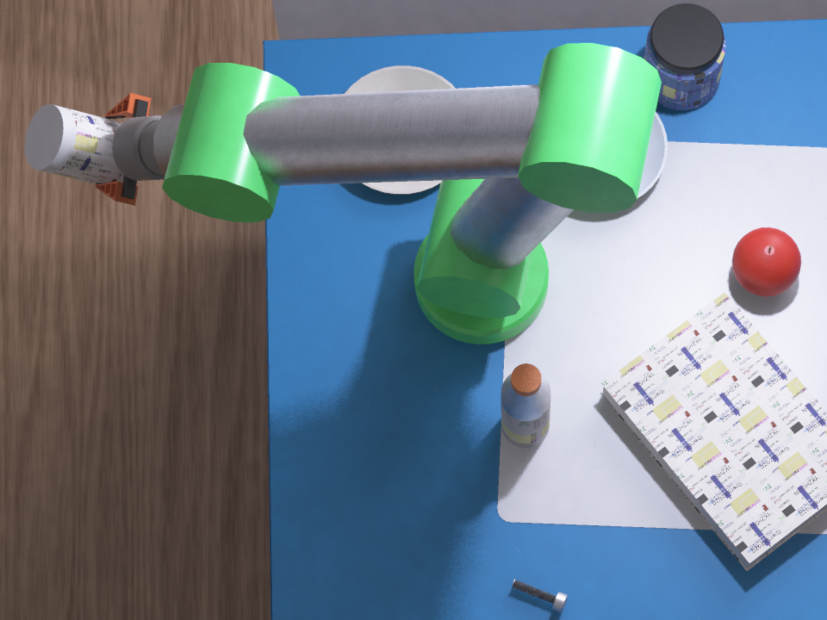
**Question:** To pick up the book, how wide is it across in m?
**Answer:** 0.17

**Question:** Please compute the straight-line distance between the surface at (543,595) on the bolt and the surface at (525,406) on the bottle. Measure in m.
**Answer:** 0.2

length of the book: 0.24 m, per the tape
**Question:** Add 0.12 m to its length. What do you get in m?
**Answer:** 0.36

